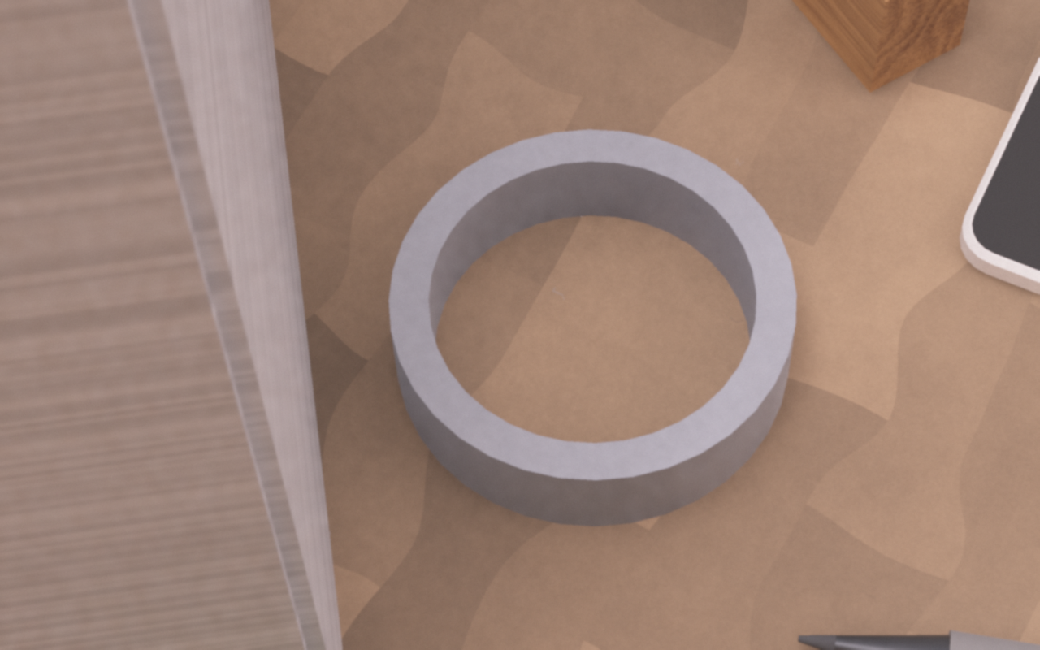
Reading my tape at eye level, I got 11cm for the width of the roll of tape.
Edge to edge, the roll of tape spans 11cm.
